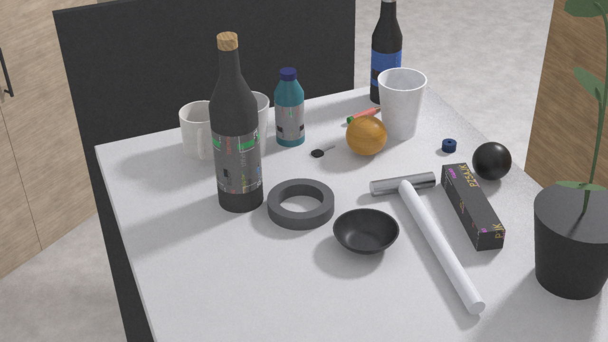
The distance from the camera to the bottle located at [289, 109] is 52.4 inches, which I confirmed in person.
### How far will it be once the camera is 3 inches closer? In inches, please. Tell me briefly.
That would be 49.4 inches.

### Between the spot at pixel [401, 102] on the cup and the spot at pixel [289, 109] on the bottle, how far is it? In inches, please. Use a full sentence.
Measured point to point, the spot at pixel [289, 109] on the bottle and the spot at pixel [401, 102] on the cup are 7.8 inches apart.

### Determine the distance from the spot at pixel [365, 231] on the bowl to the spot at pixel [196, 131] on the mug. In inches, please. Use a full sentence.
A string stretched from the spot at pixel [365, 231] on the bowl to the spot at pixel [196, 131] on the mug would measure 14 inches.

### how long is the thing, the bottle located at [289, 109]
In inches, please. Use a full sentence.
The overall length of the bottle located at [289, 109] works out to 5.8 inches.

